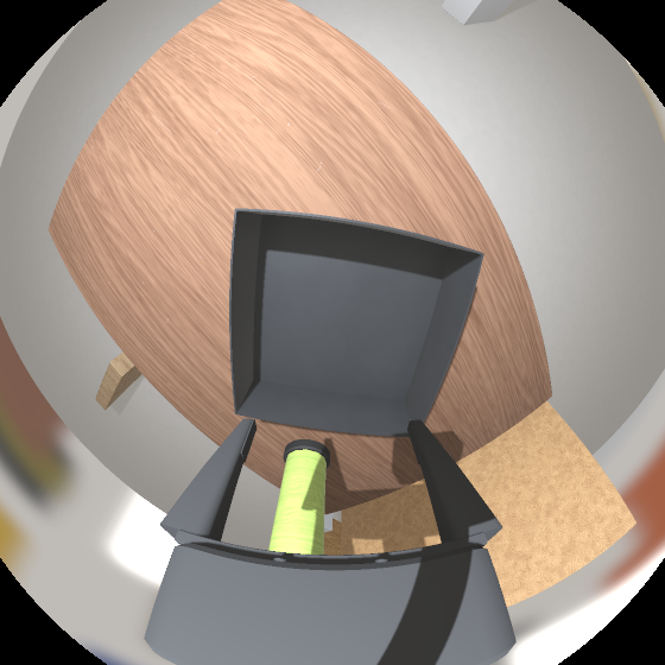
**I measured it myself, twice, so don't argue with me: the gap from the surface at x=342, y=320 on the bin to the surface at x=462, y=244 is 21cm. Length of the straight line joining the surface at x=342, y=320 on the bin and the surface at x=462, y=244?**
Straight line: 21cm.

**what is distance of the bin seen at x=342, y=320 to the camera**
The depth is 36cm.

